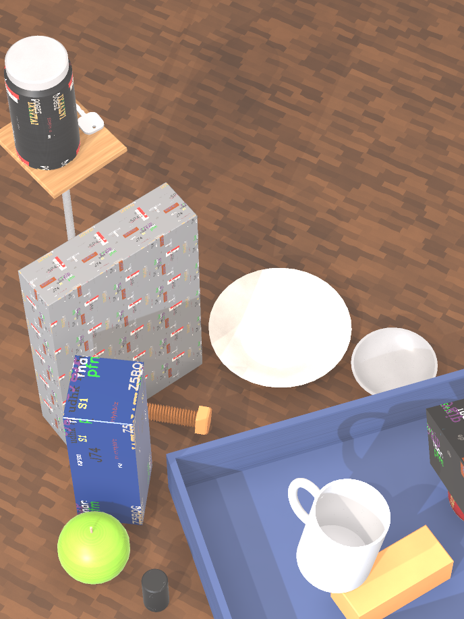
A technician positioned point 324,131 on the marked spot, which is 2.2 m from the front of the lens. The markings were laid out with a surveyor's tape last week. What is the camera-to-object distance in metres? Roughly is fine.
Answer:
2.2 m
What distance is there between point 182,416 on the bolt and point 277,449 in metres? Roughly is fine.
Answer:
0.1 m
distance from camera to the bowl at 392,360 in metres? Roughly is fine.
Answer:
2 m
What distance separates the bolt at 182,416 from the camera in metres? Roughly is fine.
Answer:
2 m
